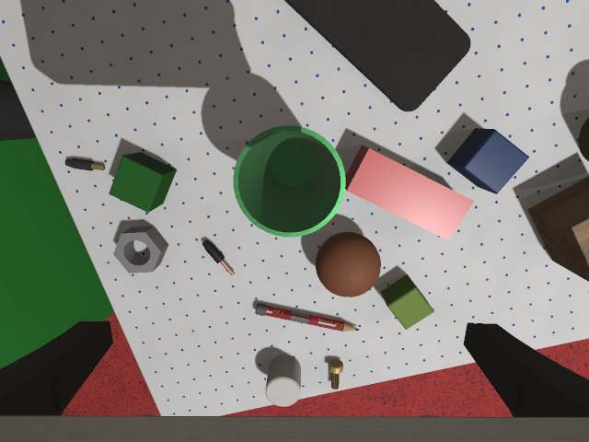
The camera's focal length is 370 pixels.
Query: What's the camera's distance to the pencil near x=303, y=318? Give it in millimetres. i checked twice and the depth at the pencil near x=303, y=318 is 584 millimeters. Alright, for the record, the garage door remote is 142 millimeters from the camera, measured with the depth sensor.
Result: That's 584 millimeters.
